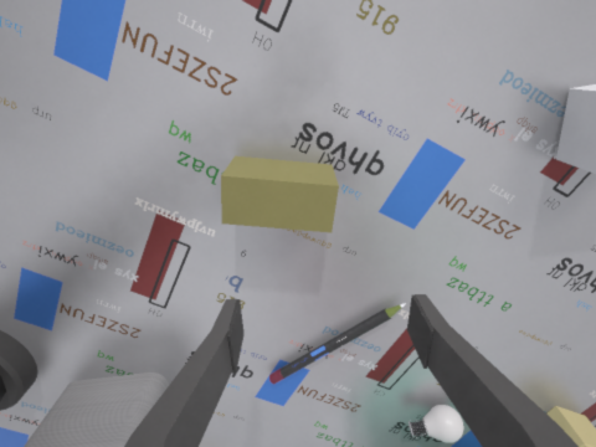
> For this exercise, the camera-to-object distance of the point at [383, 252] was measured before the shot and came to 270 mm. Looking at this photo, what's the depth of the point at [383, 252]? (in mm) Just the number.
270
